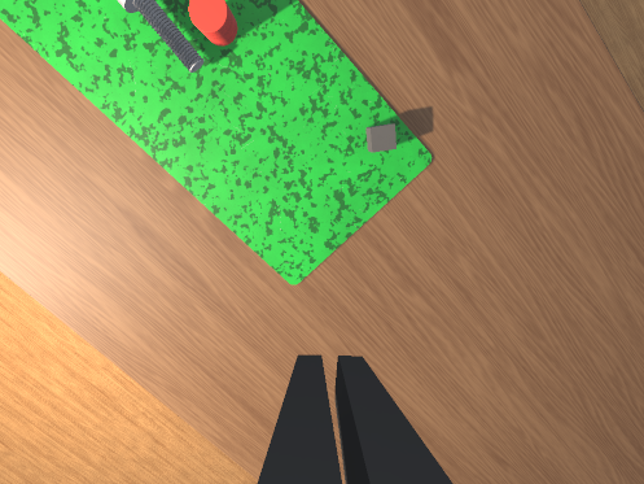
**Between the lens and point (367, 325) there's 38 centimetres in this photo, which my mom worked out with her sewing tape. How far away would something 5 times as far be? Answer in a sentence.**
It works out to 190 centimetres.

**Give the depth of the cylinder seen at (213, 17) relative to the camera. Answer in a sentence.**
The depth is 24.2 centimetres.

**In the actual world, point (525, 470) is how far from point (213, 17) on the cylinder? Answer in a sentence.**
It comes to 58.1 centimetres.

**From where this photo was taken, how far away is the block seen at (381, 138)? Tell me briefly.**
Depth: 30.1 centimetres.

